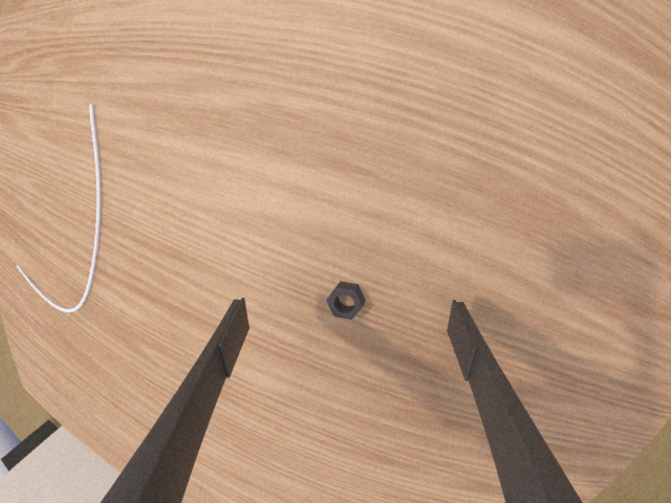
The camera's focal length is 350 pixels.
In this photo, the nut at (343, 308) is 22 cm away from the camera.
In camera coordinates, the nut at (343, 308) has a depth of 22 cm.
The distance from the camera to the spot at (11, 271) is 35.2 cm.
